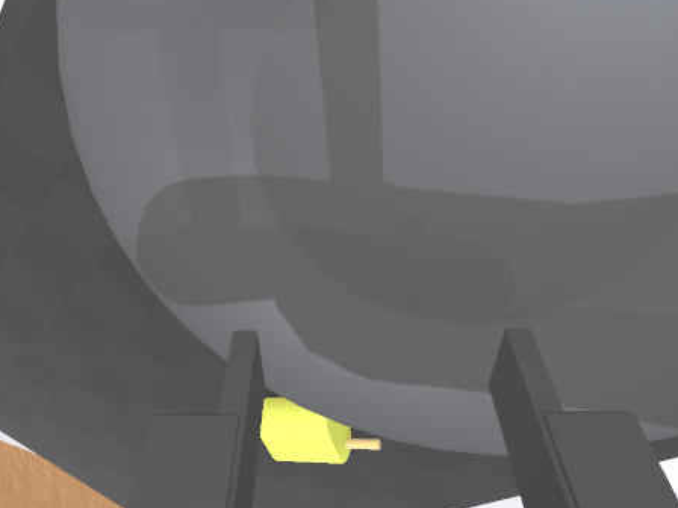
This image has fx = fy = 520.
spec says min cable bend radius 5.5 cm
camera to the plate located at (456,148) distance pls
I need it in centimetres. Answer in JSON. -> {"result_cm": 14.6}
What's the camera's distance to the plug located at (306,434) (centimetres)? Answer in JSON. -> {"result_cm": 21.8}
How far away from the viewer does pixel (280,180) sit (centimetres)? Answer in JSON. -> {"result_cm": 16.5}
